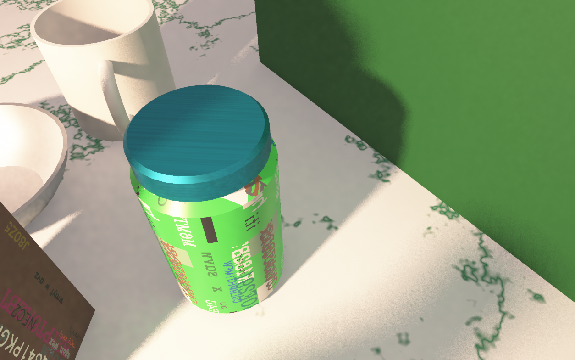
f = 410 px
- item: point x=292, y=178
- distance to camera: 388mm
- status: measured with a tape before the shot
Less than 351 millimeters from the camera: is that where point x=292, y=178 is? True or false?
False.
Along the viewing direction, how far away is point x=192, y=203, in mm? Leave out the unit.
208
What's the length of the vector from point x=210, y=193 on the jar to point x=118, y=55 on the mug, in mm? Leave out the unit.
229
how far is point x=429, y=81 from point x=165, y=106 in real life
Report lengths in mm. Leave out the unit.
198
